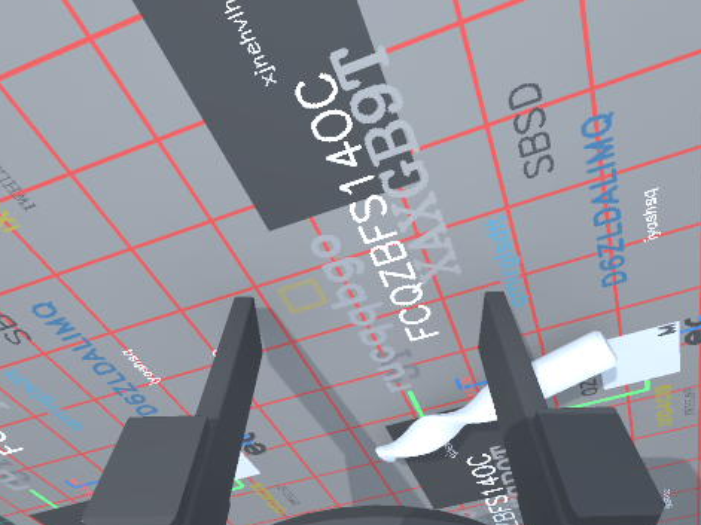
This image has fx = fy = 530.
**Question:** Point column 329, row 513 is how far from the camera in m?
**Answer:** 0.072

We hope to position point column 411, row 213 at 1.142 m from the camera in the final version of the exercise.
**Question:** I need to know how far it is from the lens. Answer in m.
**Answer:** 0.134

